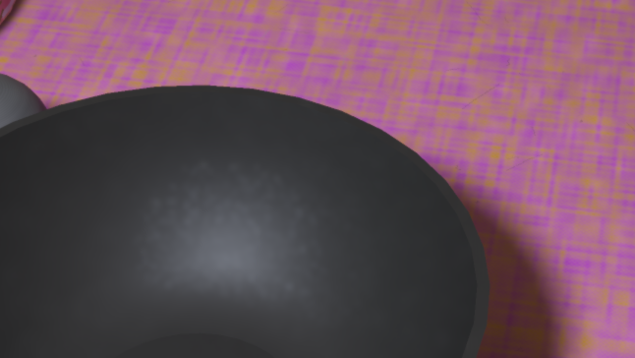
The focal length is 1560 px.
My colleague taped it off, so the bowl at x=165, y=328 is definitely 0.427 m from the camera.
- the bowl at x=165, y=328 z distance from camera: 0.427 m
